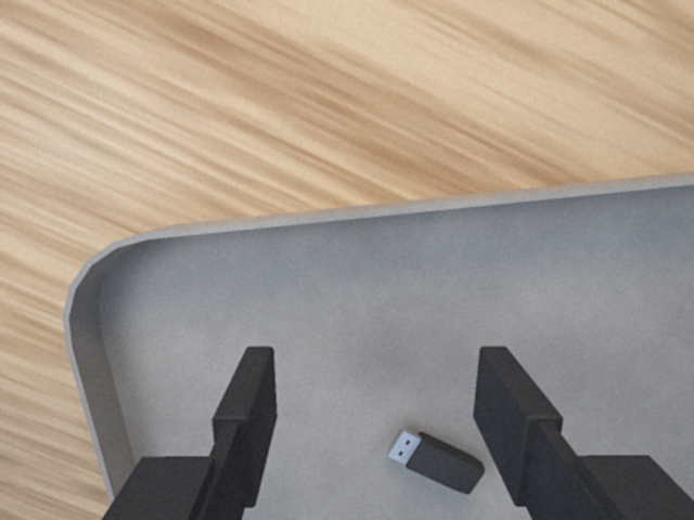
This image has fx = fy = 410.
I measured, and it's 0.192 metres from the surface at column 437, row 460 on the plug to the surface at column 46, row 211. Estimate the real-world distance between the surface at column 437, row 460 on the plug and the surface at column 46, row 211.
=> No need to estimate: it's 0.192 metres.
